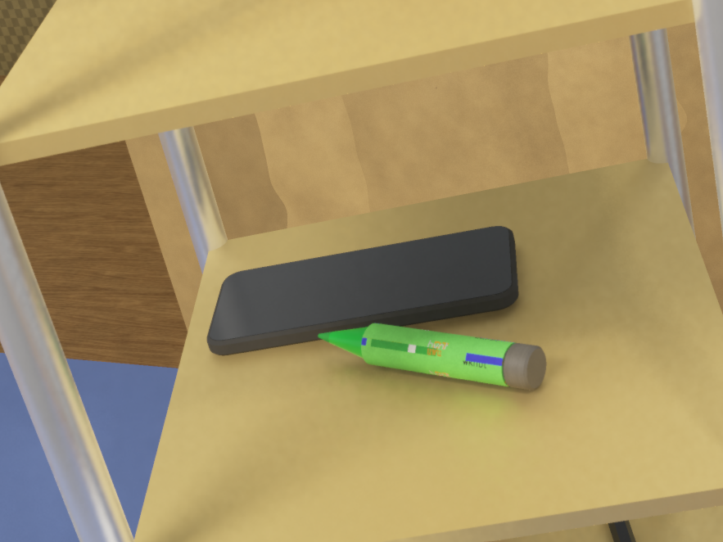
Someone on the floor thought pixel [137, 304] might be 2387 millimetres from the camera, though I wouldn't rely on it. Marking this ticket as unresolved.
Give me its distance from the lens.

3320 millimetres.

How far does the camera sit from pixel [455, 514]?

554 millimetres.

